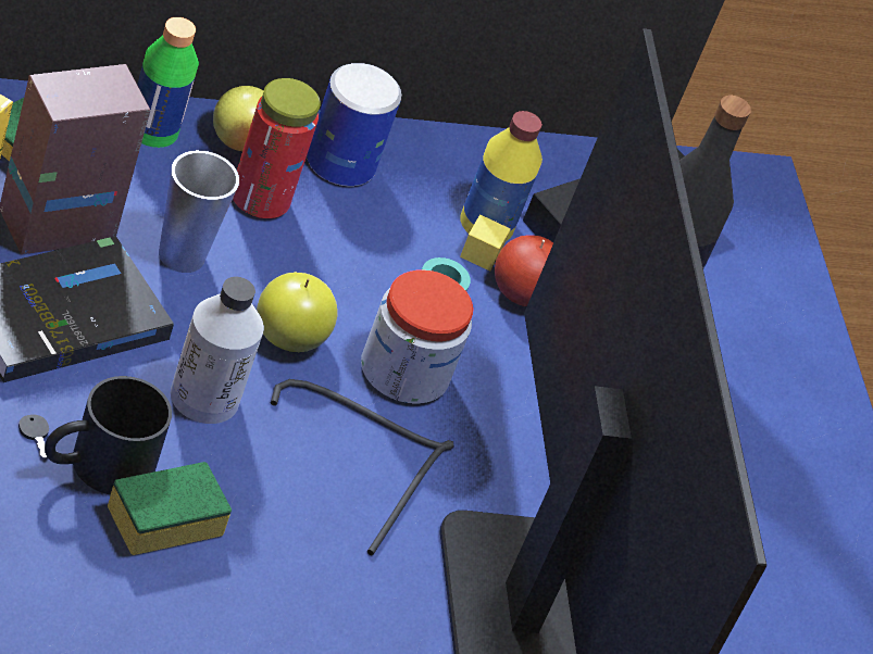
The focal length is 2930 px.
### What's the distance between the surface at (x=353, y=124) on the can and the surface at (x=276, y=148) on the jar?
Straight line: 0.11 metres.

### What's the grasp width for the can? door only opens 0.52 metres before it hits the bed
Around 0.07 metres, I'd say.

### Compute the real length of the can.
Approximately 0.12 metres.

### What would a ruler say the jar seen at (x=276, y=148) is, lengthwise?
around 0.15 metres

